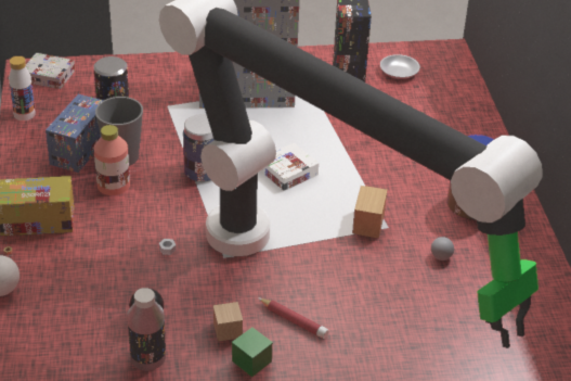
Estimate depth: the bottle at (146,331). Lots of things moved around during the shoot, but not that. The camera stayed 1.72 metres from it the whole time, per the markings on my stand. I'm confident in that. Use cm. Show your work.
Distance from the camera = 172.0 cm (your figure)
So the depth is 172.0 cm.
